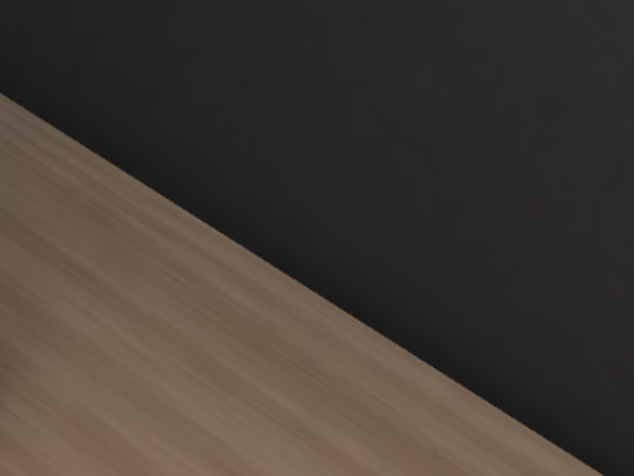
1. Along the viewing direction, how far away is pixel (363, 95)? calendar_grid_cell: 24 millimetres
Along the camera's viewing axis, pixel (363, 95) is 821 millimetres out.
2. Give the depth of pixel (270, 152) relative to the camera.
Relative to the camera, pixel (270, 152) sits at a depth of 859 millimetres.
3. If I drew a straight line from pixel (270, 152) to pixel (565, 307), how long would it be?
A string stretched from pixel (270, 152) to pixel (565, 307) would measure 110 millimetres.
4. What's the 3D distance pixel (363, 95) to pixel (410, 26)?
The vector from pixel (363, 95) to pixel (410, 26) has a length of 31 millimetres.
